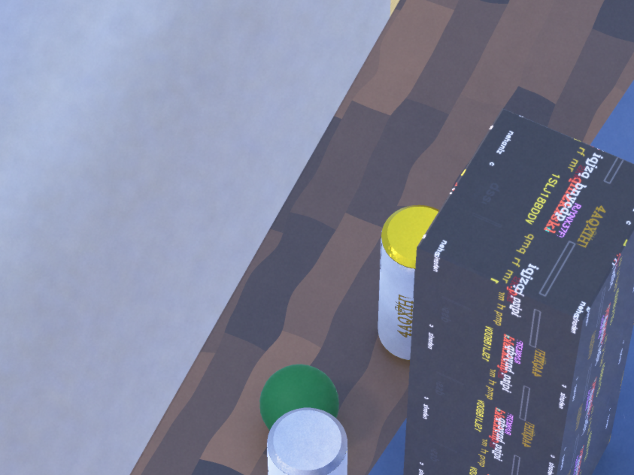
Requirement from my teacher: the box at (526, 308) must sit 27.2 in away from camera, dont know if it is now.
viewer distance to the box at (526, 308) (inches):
34.6
